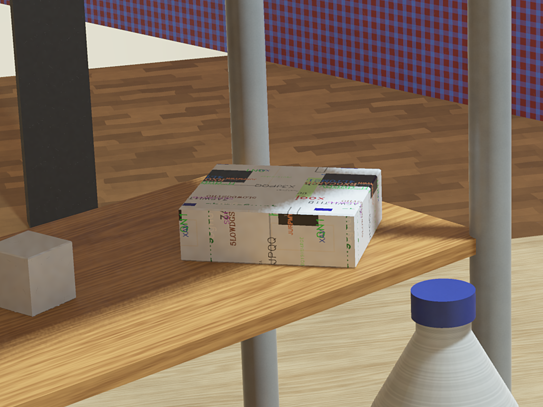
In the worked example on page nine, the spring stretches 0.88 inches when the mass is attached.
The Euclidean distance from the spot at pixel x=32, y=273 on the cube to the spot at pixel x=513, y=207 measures 135.9 inches.
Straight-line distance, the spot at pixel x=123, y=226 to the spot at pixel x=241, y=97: 4.8 inches.
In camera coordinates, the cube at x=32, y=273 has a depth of 37 inches.
